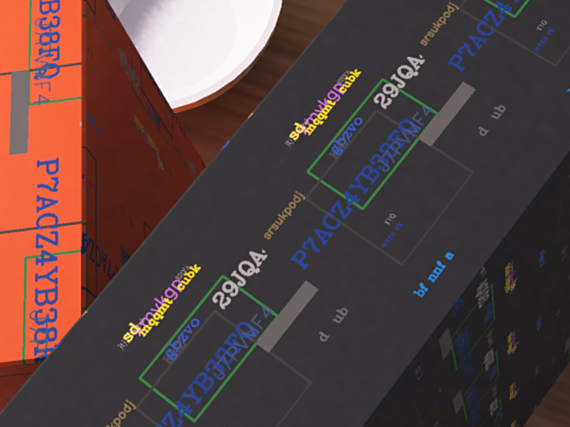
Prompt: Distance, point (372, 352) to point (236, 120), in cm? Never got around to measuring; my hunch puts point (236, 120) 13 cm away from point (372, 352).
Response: 25

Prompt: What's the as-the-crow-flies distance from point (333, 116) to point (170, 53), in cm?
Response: 24

